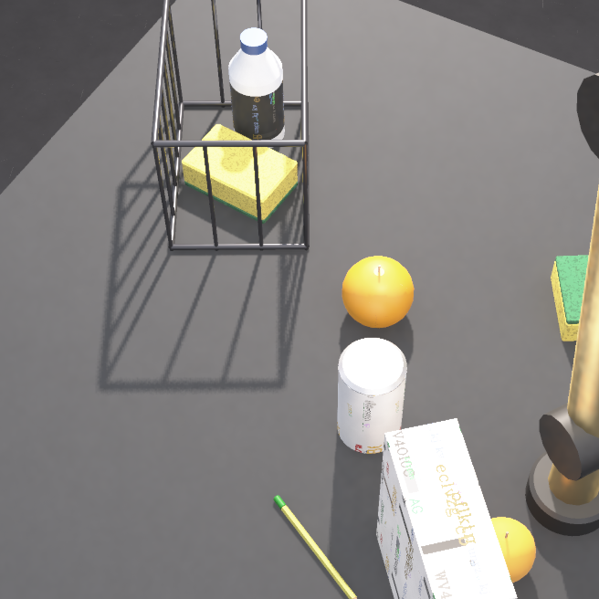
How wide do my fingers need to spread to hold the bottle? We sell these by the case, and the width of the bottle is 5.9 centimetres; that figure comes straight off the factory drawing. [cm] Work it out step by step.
True span = 5.9 cm (from the question)
No estimate is needed, so the answer is 5.9 cm.
